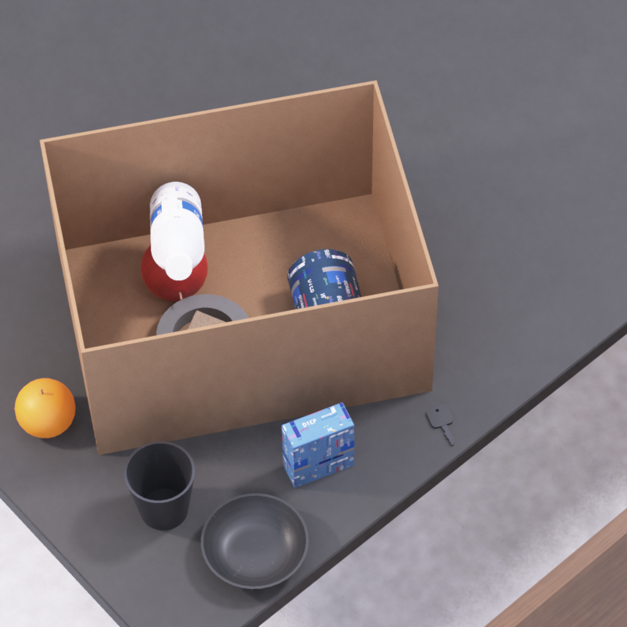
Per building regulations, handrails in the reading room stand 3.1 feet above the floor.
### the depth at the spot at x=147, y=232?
Approx. 9.6 feet.

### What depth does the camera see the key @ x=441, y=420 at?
Approx. 9.2 feet.

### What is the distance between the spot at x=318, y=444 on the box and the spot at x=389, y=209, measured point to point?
Approx. 1.1 feet.

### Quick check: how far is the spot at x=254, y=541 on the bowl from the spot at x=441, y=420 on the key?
Approx. 0.9 feet.

